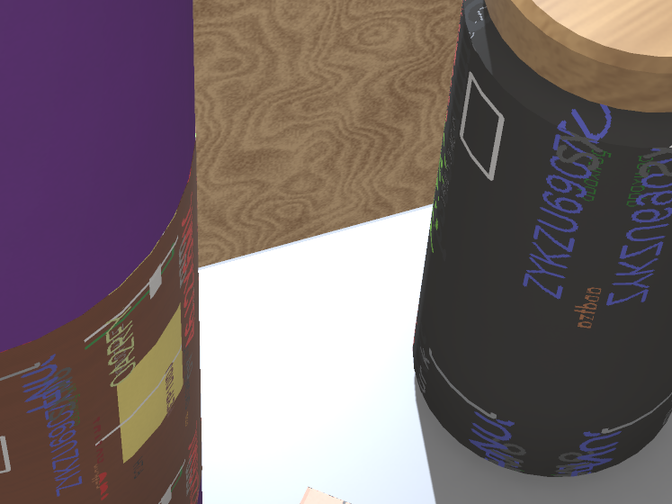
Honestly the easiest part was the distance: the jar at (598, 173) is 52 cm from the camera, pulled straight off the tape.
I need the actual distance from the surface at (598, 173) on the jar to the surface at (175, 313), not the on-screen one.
about 11.2 cm

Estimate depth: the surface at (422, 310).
about 64.4 cm

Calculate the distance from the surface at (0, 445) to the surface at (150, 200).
about 7.1 cm

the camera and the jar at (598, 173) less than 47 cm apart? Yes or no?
no

